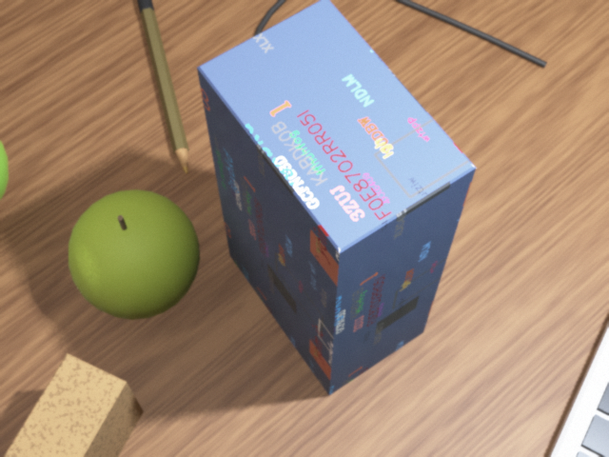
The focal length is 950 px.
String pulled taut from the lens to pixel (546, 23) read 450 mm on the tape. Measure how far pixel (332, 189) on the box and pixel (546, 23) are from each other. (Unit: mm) Straight line: 236 mm.
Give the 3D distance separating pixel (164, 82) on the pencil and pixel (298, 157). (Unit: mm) I get 182 mm.
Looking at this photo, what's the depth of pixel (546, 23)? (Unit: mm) Using the given value, 450 mm.
